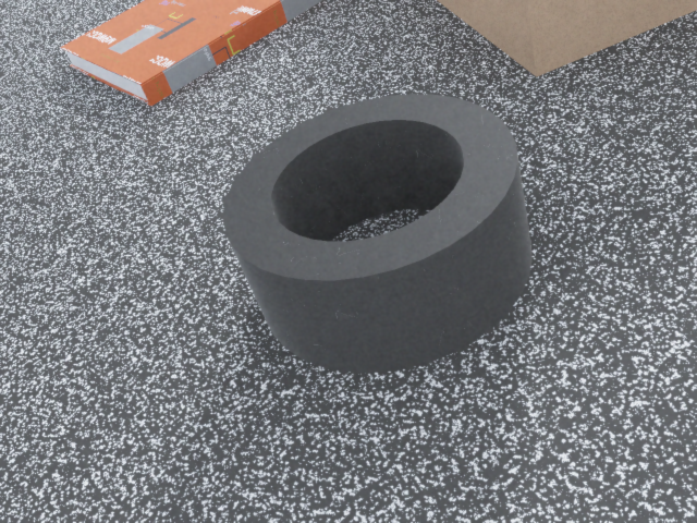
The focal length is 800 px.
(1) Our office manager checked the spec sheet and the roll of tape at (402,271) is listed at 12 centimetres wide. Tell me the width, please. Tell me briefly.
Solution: The true width of the roll of tape at (402,271) is 12 centimetres.
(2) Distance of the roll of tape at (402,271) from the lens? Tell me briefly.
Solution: Measured from the camera, the roll of tape at (402,271) is 29.6 centimetres away.
